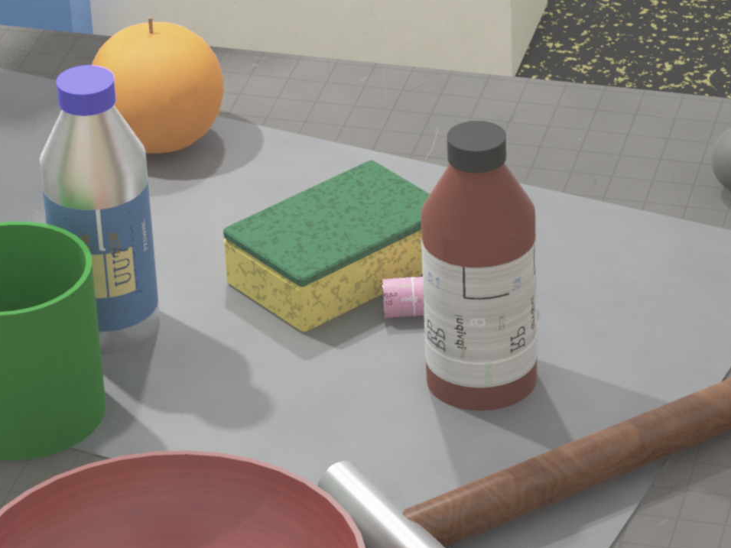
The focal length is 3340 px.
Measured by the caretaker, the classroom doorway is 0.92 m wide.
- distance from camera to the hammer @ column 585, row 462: 1.67 m
